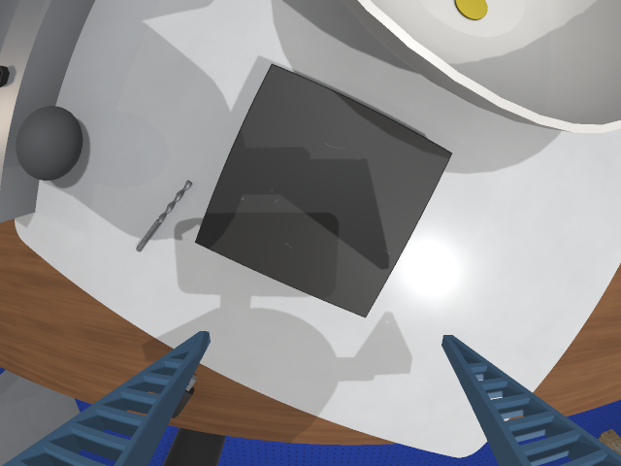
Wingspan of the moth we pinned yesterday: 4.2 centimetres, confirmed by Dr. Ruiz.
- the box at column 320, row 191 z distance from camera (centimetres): 14.2
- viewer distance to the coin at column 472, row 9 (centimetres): 13.1
